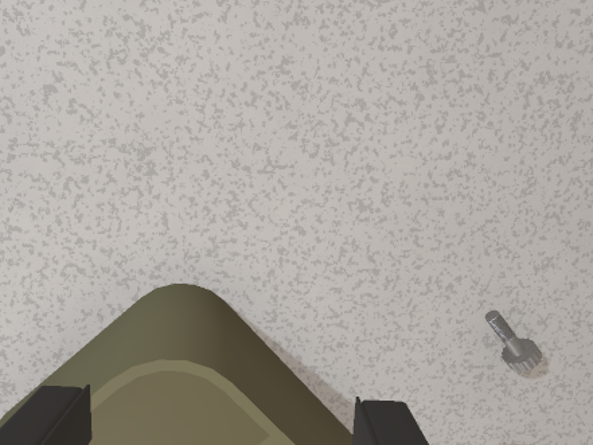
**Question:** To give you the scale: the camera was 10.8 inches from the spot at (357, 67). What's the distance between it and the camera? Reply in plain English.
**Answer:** 10.8 inches, going by the figure you gave.

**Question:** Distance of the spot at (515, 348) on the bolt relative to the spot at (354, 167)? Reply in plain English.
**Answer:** I get 6.3 inches.

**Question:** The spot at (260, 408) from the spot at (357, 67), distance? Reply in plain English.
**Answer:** Straight line: 7.5 inches.

